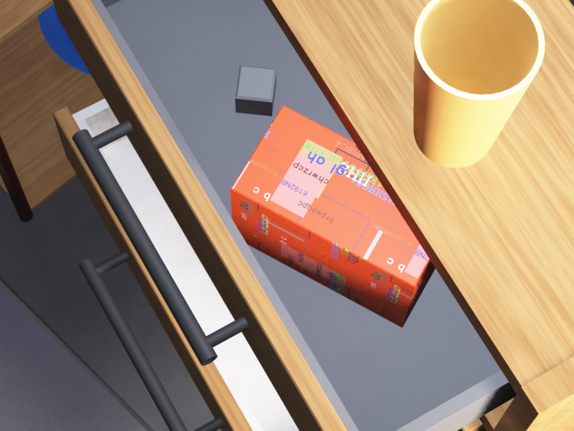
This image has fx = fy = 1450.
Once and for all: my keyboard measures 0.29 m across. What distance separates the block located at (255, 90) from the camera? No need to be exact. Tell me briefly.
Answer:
0.93 m from the camera.
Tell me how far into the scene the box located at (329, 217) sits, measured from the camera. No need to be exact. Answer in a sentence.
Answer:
That's 0.83 m.
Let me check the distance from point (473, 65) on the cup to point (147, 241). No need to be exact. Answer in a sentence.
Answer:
The distance is about 0.22 m.
